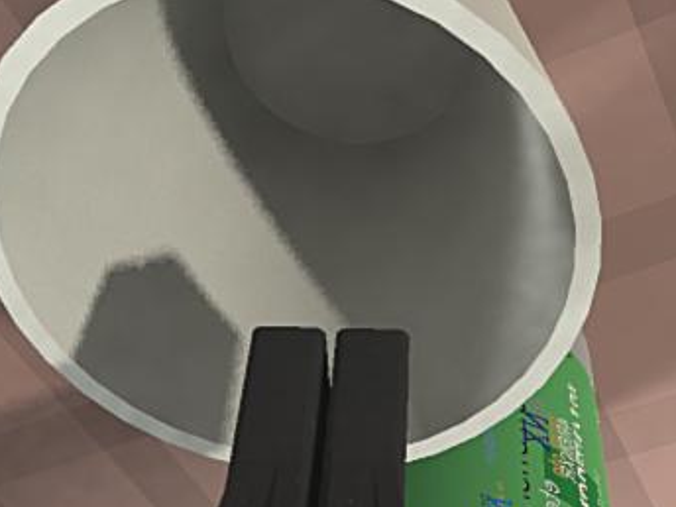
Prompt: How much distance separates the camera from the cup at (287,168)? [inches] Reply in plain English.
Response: The depth is 7.2 inches.

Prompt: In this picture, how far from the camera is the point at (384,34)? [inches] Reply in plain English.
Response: Looks like 7 inches.

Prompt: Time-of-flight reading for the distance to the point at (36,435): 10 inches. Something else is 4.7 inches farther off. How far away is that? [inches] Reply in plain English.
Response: It works out to 14.7 inches.

